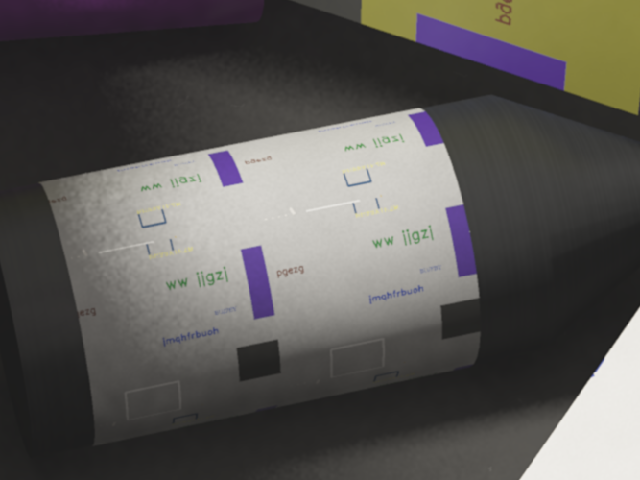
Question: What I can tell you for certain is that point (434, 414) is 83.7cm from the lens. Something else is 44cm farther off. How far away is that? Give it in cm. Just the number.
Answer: 127.7

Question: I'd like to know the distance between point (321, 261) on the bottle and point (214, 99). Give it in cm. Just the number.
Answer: 13.8

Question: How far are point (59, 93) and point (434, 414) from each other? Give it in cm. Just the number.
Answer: 15.9

